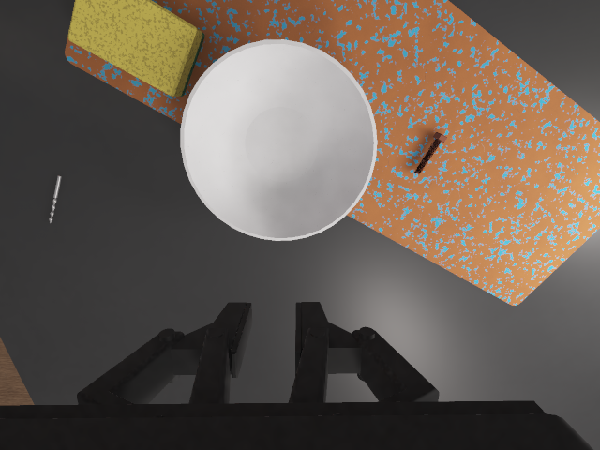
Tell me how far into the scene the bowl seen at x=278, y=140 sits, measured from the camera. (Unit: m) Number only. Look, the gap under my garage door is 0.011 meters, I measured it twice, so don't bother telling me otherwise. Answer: 0.3
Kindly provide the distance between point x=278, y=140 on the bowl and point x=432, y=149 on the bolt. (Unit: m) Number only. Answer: 0.159
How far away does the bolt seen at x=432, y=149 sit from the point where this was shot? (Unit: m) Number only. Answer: 0.301
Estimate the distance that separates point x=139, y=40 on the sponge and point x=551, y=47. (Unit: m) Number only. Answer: 0.374
